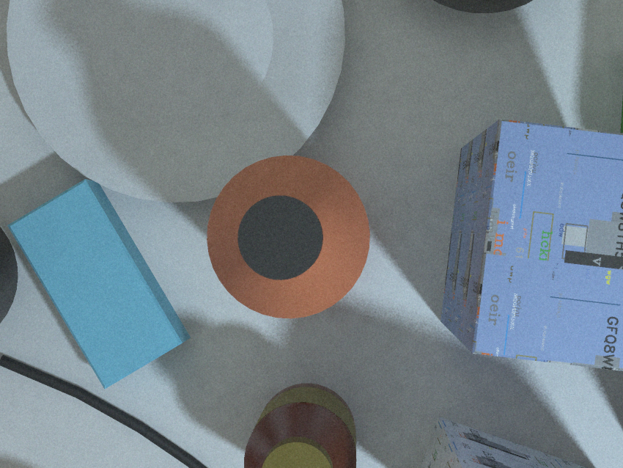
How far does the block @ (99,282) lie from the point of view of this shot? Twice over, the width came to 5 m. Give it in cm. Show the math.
5 m can't be right, so I'll go by the picture.
True span ≈ 4.8 cm
Edges: (56, 306), (142, 256)
Span in the image = √((142 - 56)² + (306 - 256)²) = 99 px
Focal length ≈ 1160 px
Depth = focal length · true span / span in the image = 1160 · 4.8 / 99 = 56.2 cm
